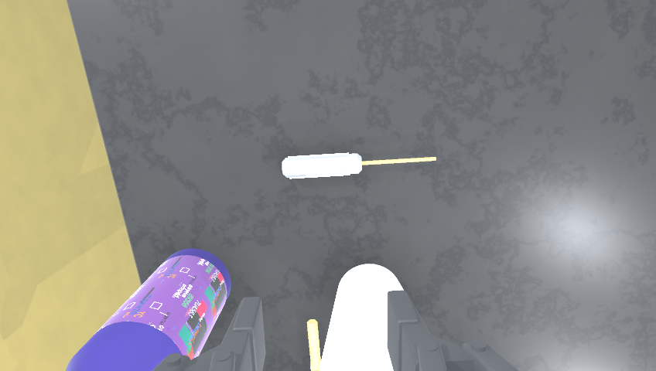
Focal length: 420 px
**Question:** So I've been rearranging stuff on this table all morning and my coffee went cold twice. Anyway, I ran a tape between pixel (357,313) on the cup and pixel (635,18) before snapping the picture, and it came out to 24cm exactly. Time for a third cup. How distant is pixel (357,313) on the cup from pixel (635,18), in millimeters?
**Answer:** Straight line: 240 millimeters.

